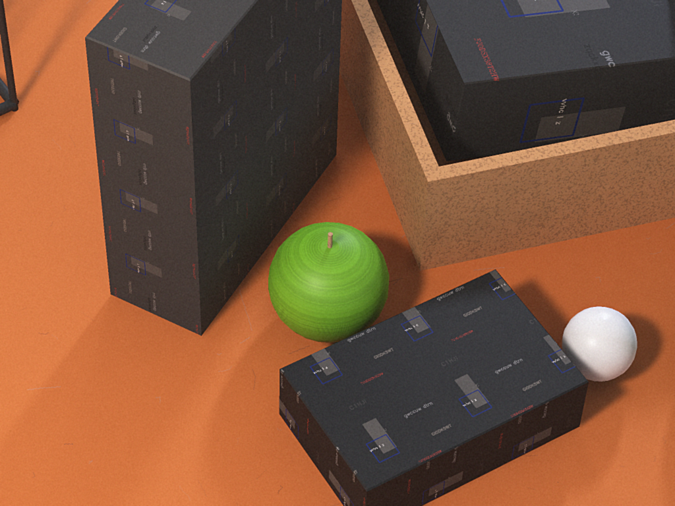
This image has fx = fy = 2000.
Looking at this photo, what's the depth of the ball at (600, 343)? 1047 mm
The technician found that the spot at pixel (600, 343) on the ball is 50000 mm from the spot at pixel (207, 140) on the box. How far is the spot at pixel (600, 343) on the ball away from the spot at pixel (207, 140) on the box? That 50000 mm doesn't fit this picture. I'd estimate 235 mm.
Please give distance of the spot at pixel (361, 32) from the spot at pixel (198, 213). 189 mm
